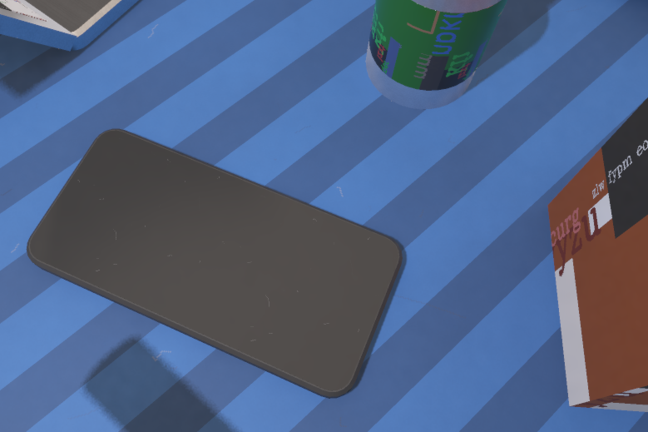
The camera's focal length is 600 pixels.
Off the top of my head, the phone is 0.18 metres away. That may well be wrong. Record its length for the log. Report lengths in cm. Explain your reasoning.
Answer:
Distance from the camera: about 24.6 cm
Opposite edges: (65, 184), (376, 326)
Size in the image = sqrt((376 - 65)^2 + (326 - 184)^2) = 342 px
Real size = distance from the camera * size in the image / focal length = 24.6 * 342 / 600 = 14.0 cm
